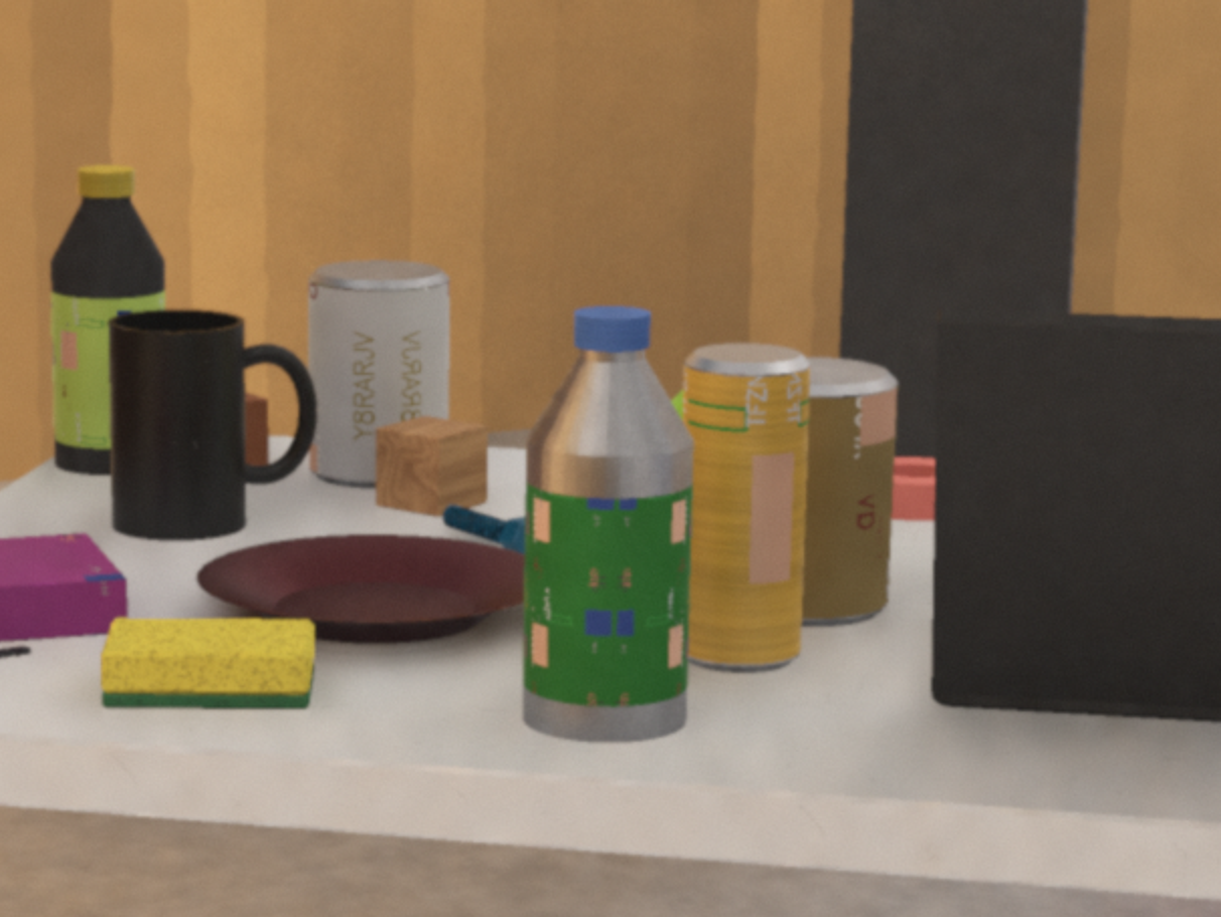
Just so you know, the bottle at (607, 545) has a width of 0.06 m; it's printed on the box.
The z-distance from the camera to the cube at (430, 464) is 1.62 m.
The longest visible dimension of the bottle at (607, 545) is 0.16 m.
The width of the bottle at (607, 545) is 0.06 m.
